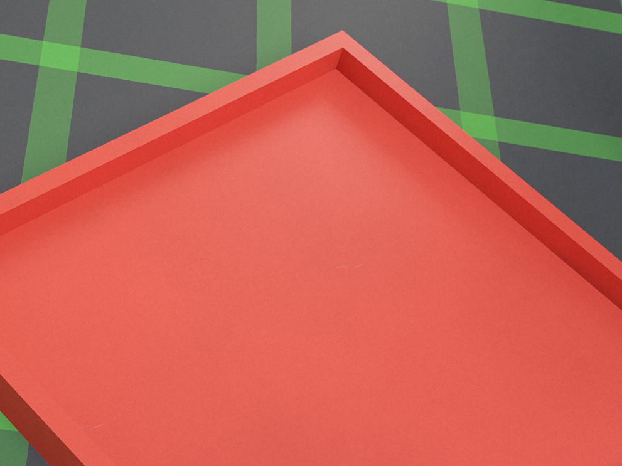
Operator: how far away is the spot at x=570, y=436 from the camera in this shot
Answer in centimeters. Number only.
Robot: 32.9
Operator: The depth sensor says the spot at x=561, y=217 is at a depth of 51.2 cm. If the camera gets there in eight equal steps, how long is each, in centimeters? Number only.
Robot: 6.4
